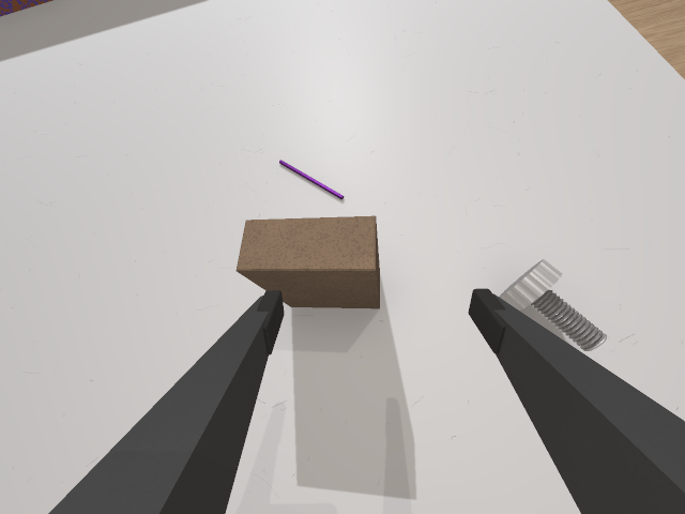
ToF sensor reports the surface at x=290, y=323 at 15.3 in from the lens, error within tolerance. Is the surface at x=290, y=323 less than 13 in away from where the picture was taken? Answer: no
